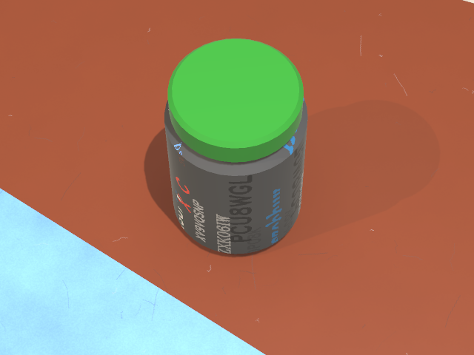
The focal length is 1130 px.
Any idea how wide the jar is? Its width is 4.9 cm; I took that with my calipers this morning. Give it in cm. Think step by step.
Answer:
Real size ≈ 4.9 cm (your figure)
There's nothing to calculate: the width is 4.9 cm.
